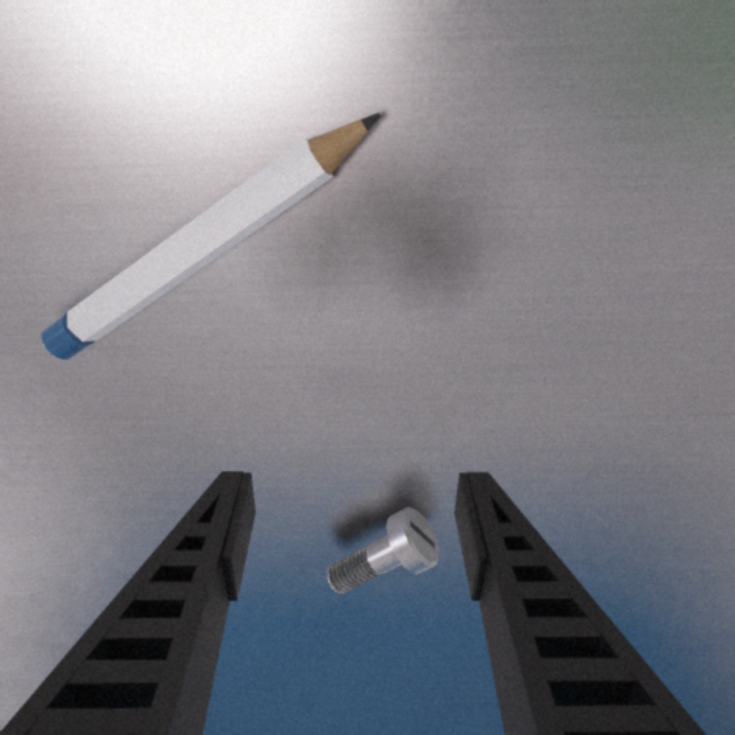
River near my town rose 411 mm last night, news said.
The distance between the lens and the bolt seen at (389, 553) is 177 mm.
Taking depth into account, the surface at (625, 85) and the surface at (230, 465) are 141 mm apart.
